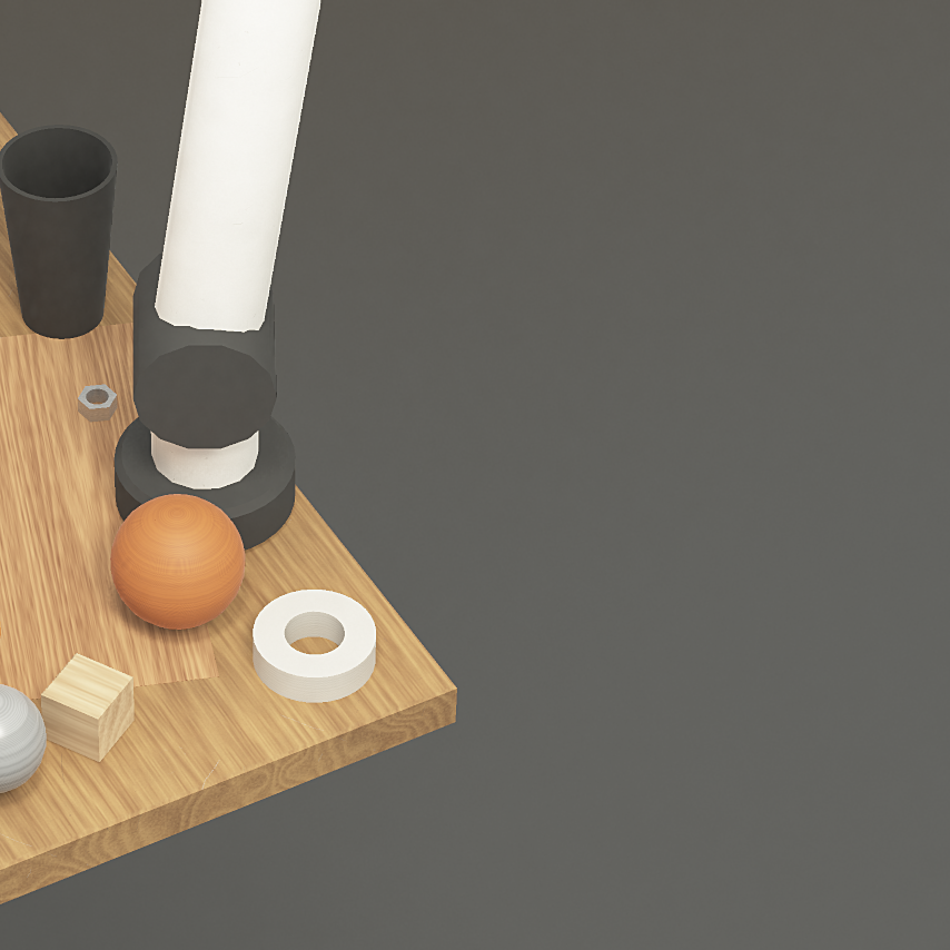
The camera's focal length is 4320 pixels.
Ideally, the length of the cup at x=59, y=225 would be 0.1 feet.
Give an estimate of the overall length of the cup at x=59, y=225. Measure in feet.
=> 0.4 feet
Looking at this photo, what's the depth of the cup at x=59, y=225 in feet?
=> 7.9 feet
